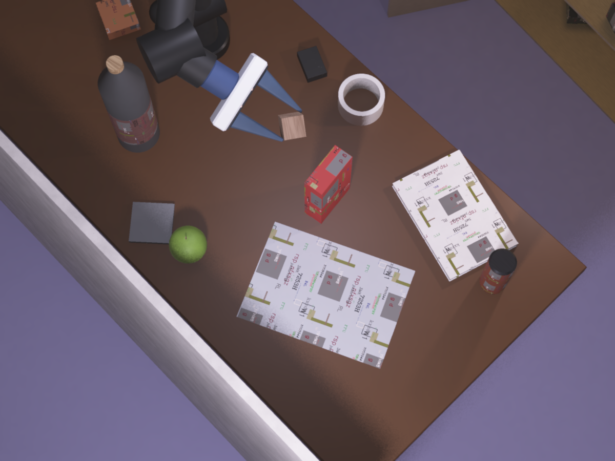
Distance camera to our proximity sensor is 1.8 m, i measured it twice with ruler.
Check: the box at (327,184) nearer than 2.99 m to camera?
Yes

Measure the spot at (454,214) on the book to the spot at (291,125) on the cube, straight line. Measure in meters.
About 0.48 m

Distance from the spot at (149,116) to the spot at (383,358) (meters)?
About 0.66 m

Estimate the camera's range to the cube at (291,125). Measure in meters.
About 1.98 m

